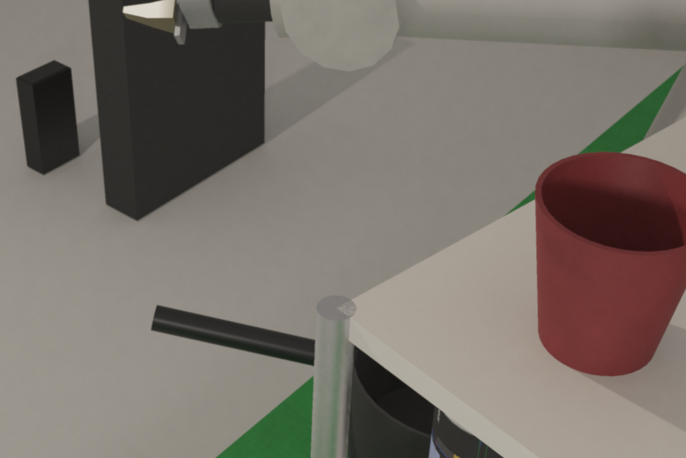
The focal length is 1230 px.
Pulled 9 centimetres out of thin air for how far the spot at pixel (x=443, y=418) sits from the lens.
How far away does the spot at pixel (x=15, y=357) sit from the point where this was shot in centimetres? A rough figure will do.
209 centimetres
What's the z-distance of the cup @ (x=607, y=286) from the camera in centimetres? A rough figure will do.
57 centimetres
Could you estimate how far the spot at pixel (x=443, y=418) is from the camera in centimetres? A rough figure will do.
71 centimetres
